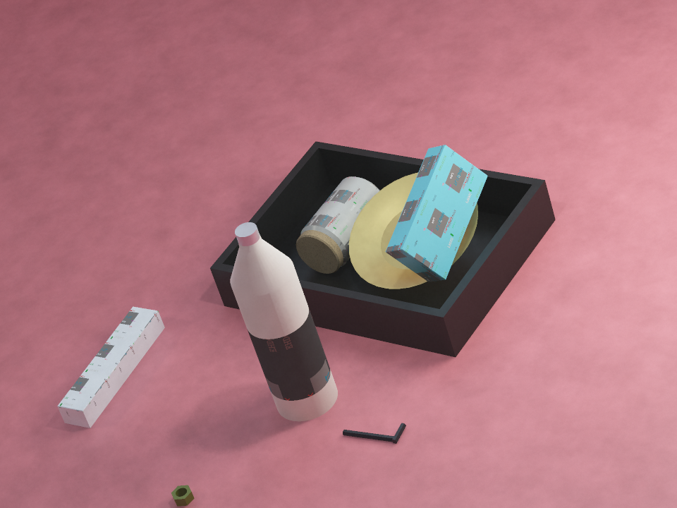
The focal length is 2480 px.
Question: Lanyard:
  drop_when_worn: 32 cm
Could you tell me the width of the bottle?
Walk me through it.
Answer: Depth: about 332.9 cm
Endpoints: (248, 331), (309, 309)
Size in the image = sqrt((309 - 248)^2 + (331 - 309)^2) = 65 px
Real size = depth * size in the image / focal length = 332.9 * 65 / 2480 = 8.7 cm
